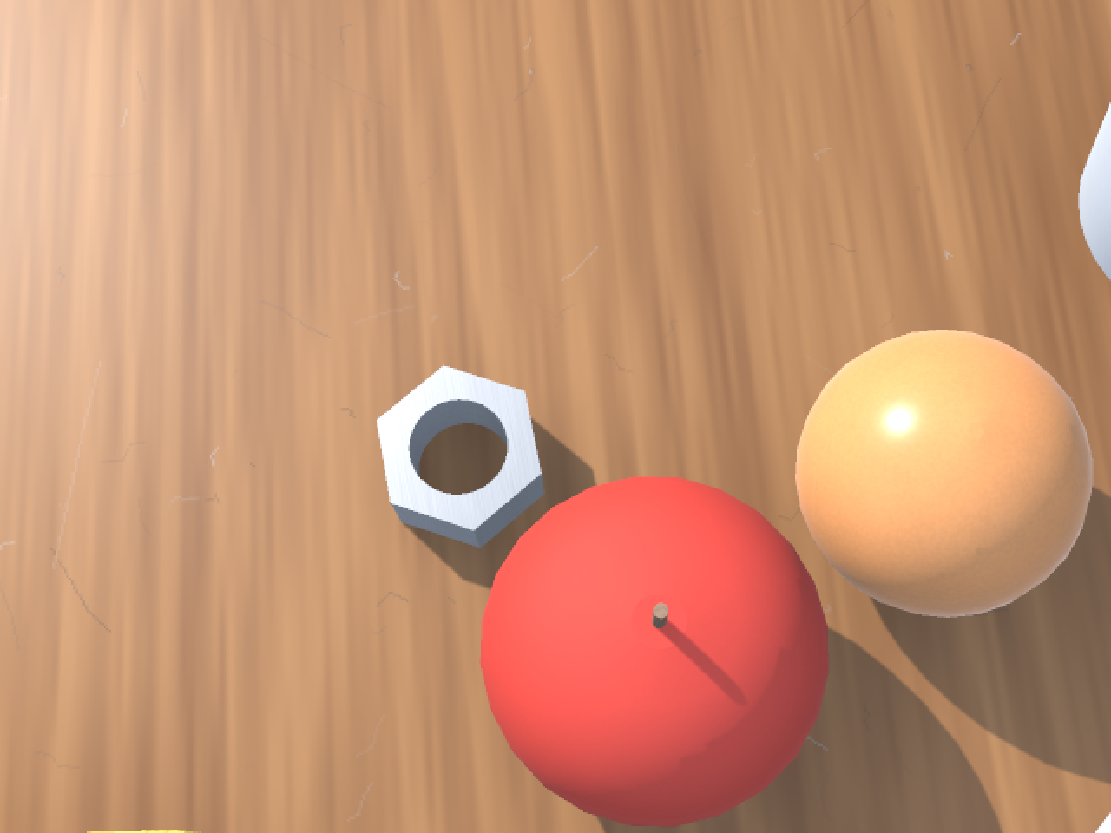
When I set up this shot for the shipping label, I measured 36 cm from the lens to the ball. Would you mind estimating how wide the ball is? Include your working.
Distance = 36.0 cm (your figure)
Edge pixels: (804, 426), (1084, 519)
Span in pixels = √((1084 − 804)² + (519 − 426)²) = 295 px
Focal length ≈ 1440 px
Actual span = distance × span in pixels ÷ focal length = 36.0 × 295 ÷ 1440 = 7.4 cm
